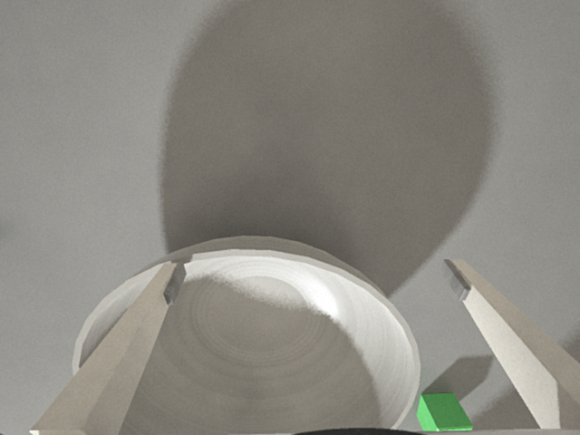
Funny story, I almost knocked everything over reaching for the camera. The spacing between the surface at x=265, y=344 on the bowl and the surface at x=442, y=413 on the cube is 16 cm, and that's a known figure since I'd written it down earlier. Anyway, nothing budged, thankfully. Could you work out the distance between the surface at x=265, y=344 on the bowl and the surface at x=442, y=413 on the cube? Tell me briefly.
That's given as 16 cm.
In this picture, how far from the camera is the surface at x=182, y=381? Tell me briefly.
The depth is 18.9 cm.
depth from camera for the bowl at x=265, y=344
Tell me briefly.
The depth is 20.3 cm.
